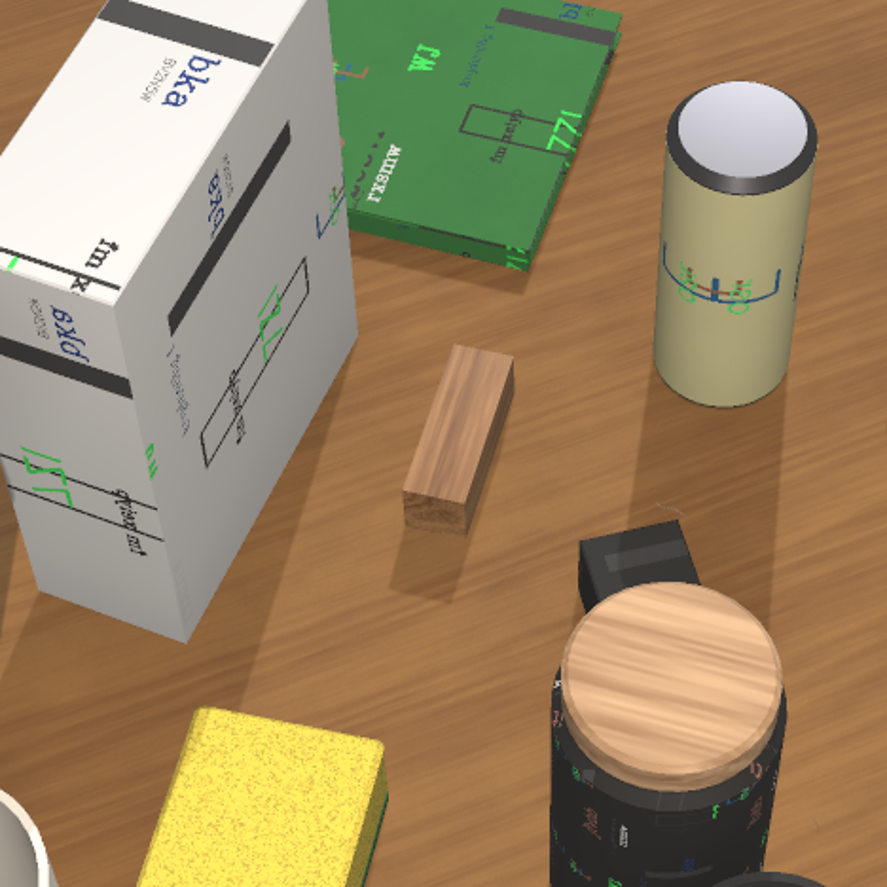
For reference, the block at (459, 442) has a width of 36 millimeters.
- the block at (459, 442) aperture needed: 36 millimeters.
